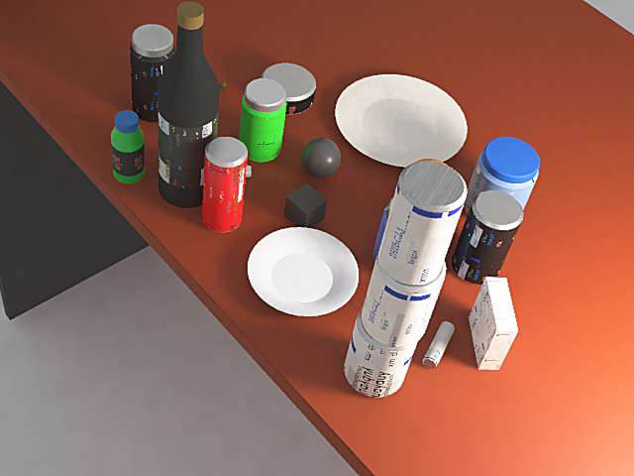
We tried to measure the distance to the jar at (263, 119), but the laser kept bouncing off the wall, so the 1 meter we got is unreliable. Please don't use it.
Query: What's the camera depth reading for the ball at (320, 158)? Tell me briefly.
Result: Estimated at 1.326 meters.
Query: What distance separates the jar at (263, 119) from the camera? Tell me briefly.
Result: Depth: 1.303 meters.
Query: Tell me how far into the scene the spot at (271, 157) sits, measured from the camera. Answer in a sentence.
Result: It's roughly 1.367 meters from the lens.
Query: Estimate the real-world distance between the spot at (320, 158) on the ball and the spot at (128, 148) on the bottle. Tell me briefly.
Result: Approximately 0.261 meters.
